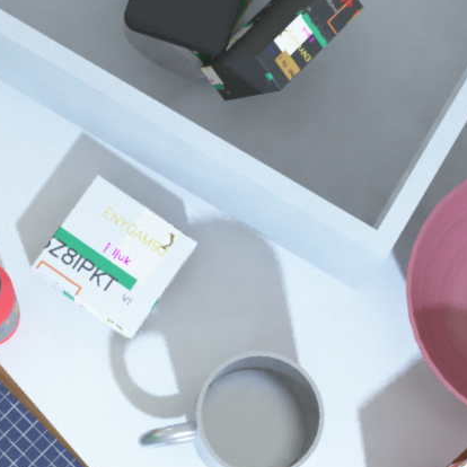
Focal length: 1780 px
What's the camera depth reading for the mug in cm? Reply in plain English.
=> The distance between the lens and the mug is 116.2 cm.
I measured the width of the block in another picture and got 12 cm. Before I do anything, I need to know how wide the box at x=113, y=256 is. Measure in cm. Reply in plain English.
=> The box at x=113, y=256 measures 8.1 cm across.
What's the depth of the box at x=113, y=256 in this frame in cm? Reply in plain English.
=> Measured from the camera, the box at x=113, y=256 is 116.1 cm away.
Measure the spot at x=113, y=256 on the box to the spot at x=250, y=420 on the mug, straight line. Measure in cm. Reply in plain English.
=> In the real scene, the spot at x=113, y=256 on the box and the spot at x=250, y=420 on the mug are separated by 14 cm, point to point.
